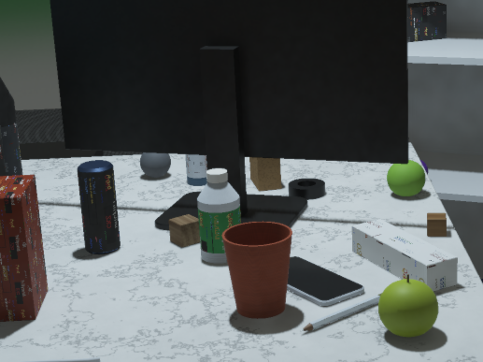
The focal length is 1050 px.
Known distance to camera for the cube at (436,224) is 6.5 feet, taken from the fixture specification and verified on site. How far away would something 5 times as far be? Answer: 32.5 feet
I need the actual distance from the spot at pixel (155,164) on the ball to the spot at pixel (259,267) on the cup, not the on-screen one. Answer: 2.6 feet
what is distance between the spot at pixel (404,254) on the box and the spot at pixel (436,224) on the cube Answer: 0.7 feet
